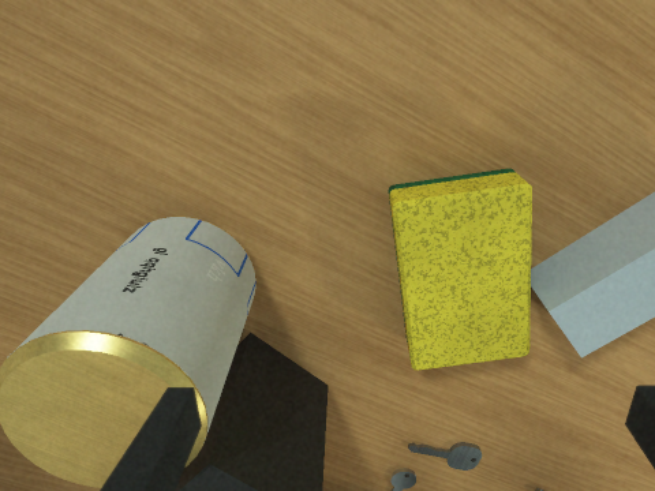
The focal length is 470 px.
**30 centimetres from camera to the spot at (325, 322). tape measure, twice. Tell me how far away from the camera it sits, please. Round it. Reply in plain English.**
Seen from the camera, the spot at (325, 322) lies at a depth of 30 centimetres.

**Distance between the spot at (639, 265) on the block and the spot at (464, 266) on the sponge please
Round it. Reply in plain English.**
A straight line from the spot at (639, 265) on the block to the spot at (464, 266) on the sponge would be 9 centimetres long.

